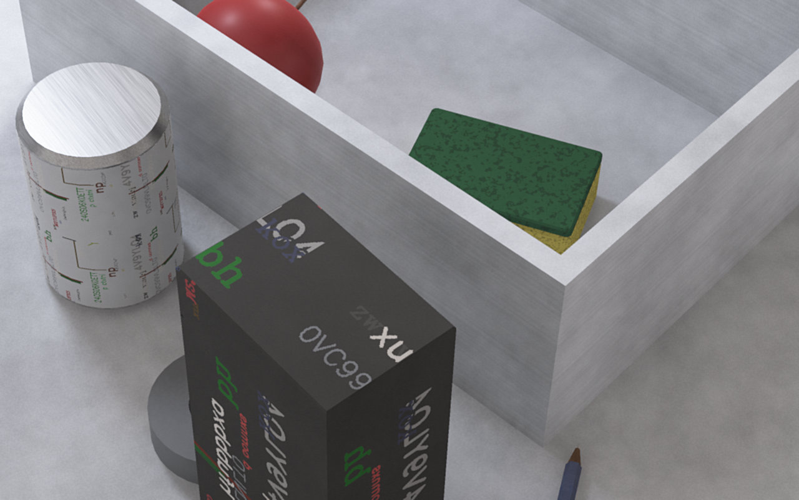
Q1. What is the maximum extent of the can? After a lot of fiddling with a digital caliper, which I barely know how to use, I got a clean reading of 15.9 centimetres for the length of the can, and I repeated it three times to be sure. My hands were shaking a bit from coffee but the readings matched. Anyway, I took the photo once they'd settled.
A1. 15.9 centimetres

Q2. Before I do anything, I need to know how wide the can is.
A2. 9.1 centimetres

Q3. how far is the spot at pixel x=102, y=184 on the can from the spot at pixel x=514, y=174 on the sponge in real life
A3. 28 centimetres

